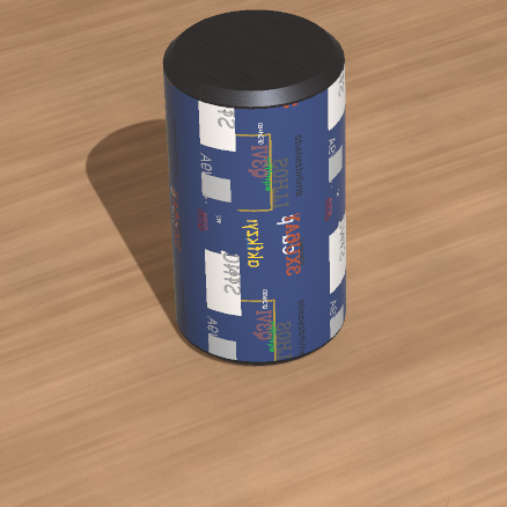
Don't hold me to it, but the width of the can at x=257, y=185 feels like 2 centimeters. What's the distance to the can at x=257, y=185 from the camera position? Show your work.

Actual size ≈ 6.5 cm
Endpoints: (169, 188), (345, 186)
Apparent size = sqrt((345 - 169)^2 + (188 - 186)^2) = 176 px
Focal length ≈ 2580 px
Depth = focal length * actual size / apparent size = 2580 * 6.5 / 176 = 95.3 cm
